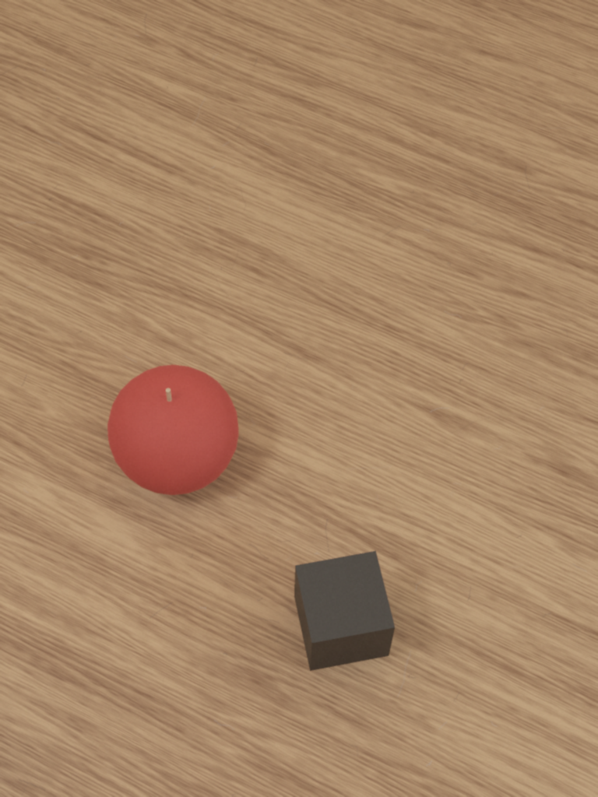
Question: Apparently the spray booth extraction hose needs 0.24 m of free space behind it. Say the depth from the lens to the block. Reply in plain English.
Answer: The camera sees the block at a depth of 0.703 m.

